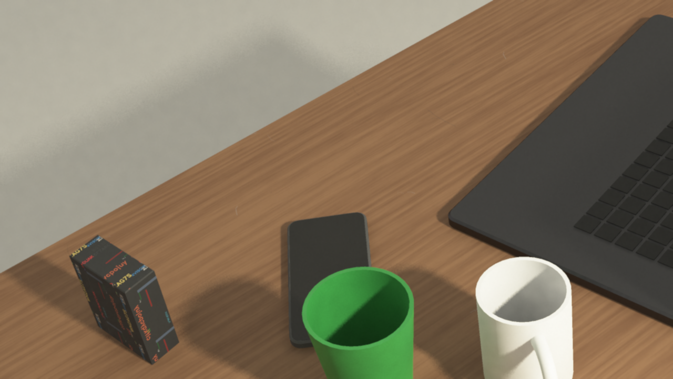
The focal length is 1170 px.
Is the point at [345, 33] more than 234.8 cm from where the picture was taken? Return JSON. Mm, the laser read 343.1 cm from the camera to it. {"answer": true}
